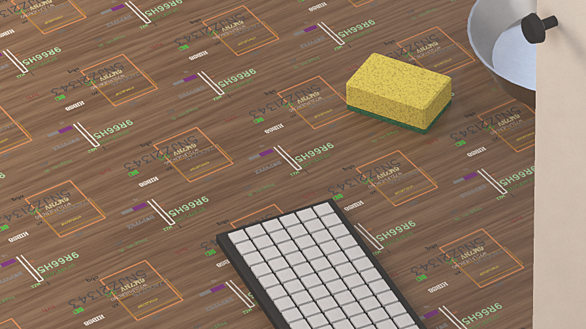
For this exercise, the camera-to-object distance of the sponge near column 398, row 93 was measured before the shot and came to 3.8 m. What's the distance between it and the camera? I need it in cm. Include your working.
Depth ≈ 380.0 cm (given)
There's nothing to calculate: the depth is 380.0 cm.
